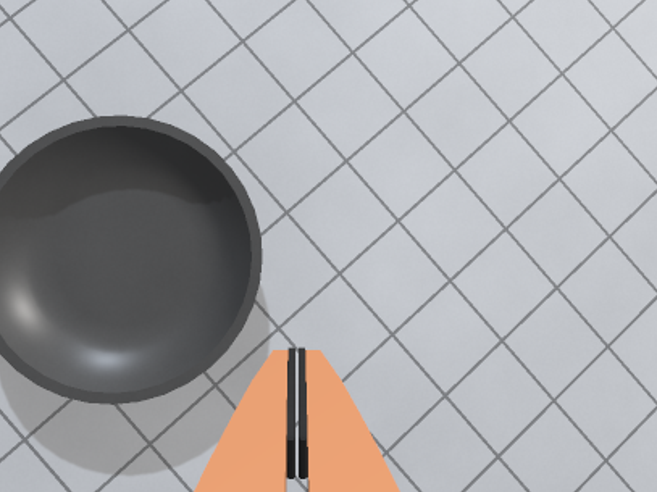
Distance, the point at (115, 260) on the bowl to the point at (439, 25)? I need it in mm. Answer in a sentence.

I get 126 mm.

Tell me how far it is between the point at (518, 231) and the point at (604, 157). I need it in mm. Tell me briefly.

About 39 mm.

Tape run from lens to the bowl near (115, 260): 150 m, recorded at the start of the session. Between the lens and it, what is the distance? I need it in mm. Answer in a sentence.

That 150 m doesn't fit this picture. I'd estimate 152 mm.

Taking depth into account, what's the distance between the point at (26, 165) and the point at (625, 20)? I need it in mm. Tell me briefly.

Somewhere around 196 mm.

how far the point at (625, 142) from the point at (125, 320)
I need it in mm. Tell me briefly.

Looks like 169 mm.

